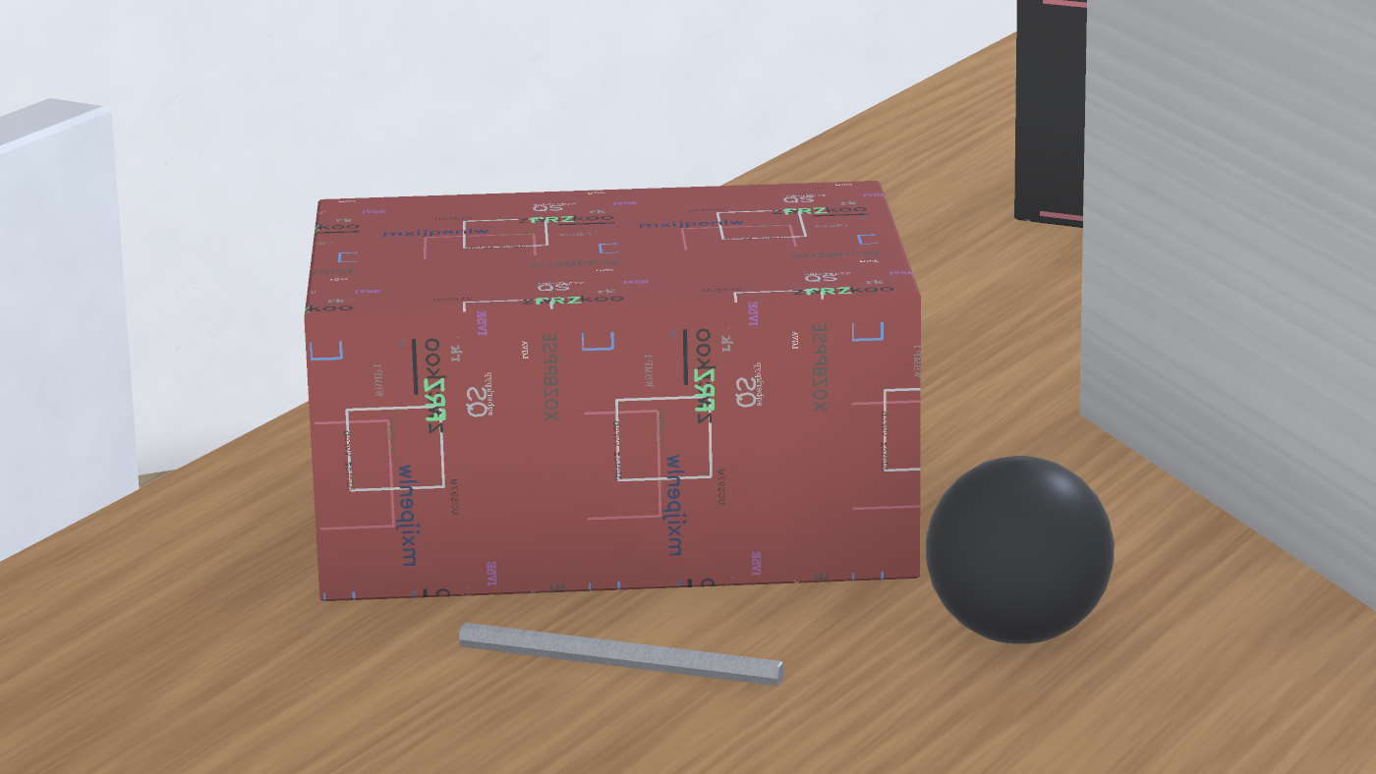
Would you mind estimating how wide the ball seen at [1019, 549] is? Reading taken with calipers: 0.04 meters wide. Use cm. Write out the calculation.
True size = 4.0 cm (as stated)
So the width is 4.0 cm.
